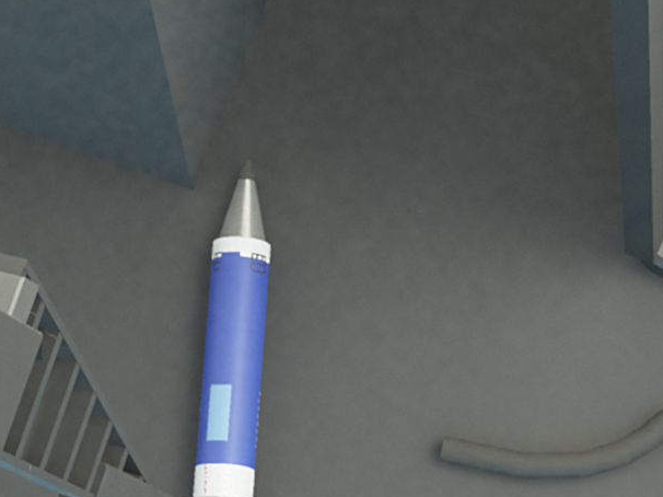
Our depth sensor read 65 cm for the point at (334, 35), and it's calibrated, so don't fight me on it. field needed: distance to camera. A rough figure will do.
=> 65 cm
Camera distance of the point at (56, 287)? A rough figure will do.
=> 63 cm
